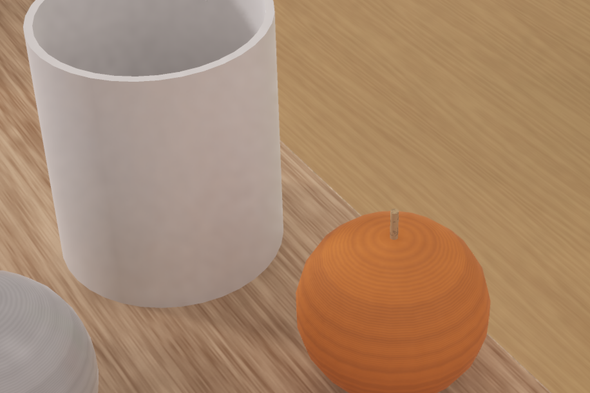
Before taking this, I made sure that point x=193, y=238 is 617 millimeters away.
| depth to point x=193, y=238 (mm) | 617 |
